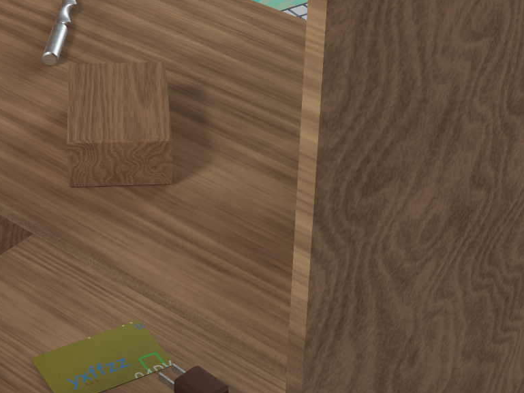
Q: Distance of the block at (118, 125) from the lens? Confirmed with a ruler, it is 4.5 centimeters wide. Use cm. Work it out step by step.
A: Real size ≈ 4.5 cm (as stated)
Edge pixels: (67, 125), (170, 123)
Size in the image = √((170 - 67)² + (125 - 123)²) = 103 px
Focal length ≈ 1380 px
Depth = focal length · real size / size in the image = 1380 · 4.5 / 103 = 60.3 cm
